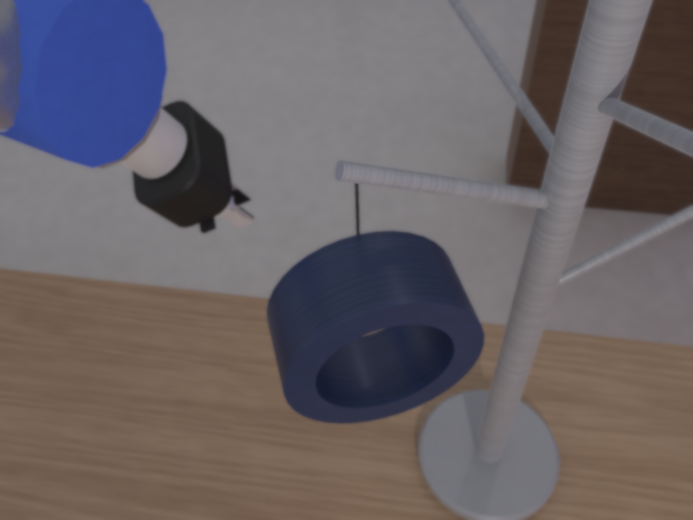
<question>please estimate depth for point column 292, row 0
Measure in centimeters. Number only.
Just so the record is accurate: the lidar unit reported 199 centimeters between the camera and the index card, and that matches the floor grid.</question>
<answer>291.2</answer>
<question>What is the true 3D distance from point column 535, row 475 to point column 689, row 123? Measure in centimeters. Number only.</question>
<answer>150.2</answer>
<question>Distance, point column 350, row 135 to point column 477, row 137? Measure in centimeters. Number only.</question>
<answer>42.9</answer>
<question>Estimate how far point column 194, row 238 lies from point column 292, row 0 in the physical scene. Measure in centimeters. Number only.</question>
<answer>138.2</answer>
